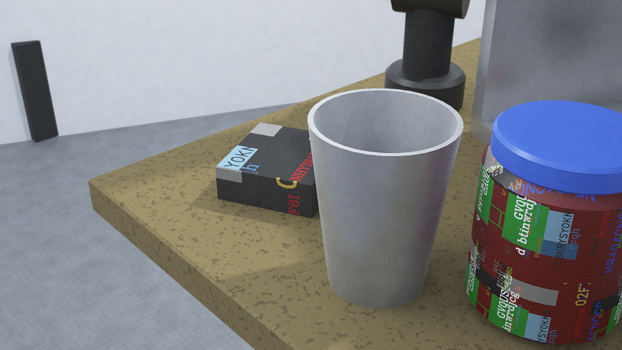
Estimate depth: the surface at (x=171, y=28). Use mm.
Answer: 2620 mm.
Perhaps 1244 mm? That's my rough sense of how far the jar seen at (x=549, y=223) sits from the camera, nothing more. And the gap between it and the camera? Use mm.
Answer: 348 mm.
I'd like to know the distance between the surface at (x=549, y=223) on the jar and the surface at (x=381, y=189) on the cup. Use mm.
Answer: 84 mm.
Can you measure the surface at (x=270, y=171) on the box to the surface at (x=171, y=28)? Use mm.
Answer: 2241 mm.
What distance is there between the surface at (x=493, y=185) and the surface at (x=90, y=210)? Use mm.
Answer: 2025 mm.
